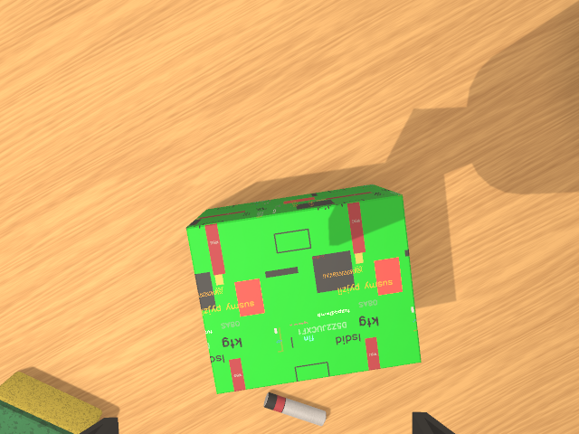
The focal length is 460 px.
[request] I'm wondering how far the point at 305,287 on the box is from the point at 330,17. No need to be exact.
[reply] Looks like 17 cm.
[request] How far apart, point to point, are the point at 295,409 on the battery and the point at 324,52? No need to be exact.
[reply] ~24 cm
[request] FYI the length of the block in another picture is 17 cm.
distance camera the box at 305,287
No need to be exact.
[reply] Roughly 24 cm from the viewpoint.
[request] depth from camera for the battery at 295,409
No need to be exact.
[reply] Close to 32 cm.
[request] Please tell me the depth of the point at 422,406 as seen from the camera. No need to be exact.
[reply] Around 33 cm.
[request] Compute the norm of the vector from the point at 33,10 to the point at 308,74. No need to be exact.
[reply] Somewhere around 18 cm.
